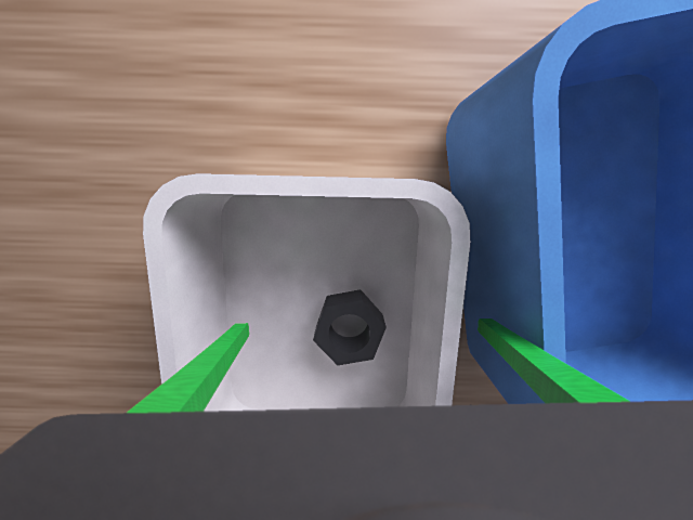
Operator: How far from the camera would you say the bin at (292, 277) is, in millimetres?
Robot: Roughly 197 mm.
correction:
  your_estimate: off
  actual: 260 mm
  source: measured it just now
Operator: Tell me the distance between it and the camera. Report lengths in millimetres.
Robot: 260 mm.
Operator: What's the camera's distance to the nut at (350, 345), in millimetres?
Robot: Roughly 258 mm.
